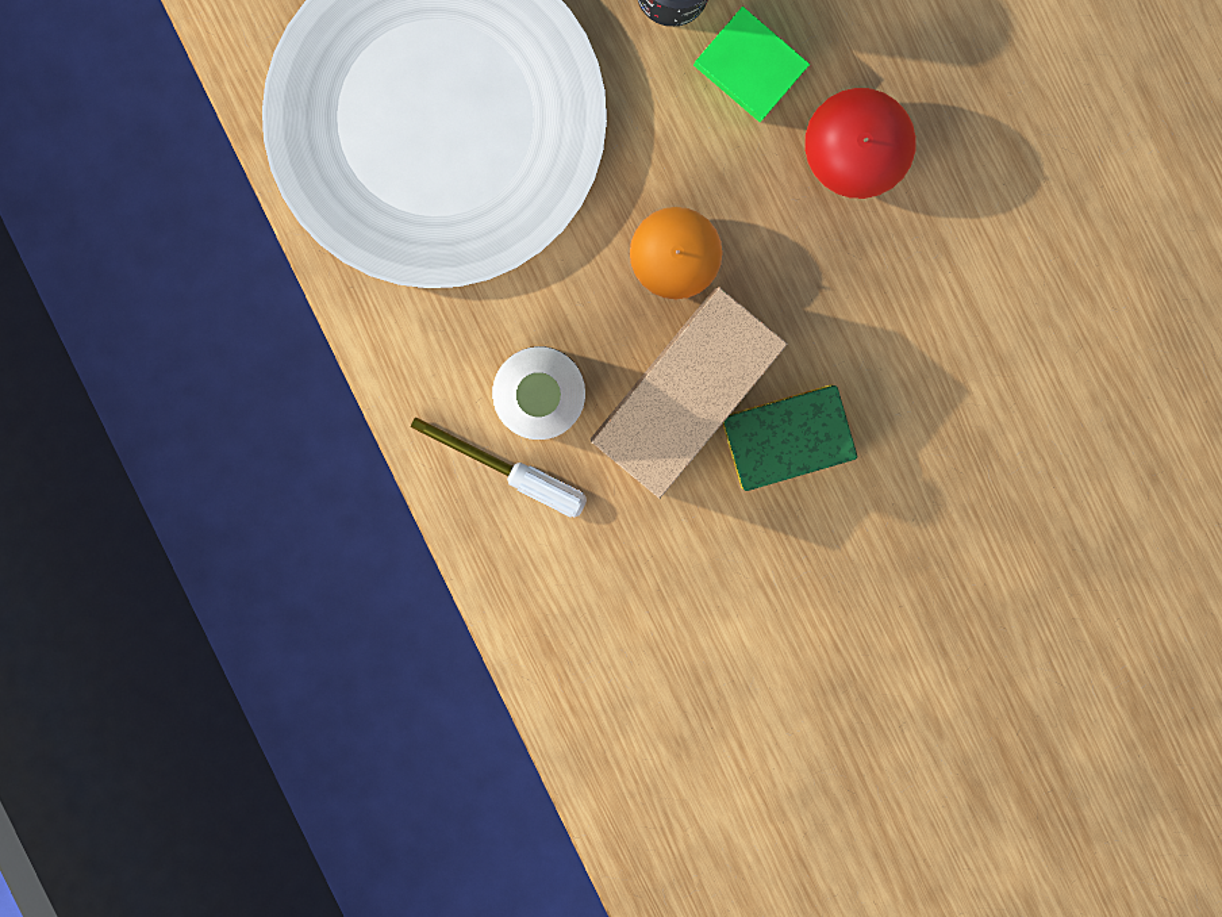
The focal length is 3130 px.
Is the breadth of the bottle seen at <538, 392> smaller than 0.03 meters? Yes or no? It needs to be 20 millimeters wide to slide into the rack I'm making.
No
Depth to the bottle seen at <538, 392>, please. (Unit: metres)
The camera is 2.1 meters from the bottle seen at <538, 392>.
